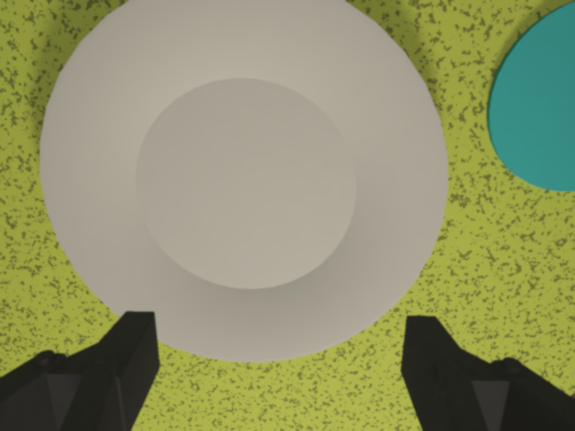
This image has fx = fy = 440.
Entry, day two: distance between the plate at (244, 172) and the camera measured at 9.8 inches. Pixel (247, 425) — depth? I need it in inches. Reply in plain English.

It's 12.8 inches away.

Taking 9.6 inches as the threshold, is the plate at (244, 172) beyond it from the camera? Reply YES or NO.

YES.

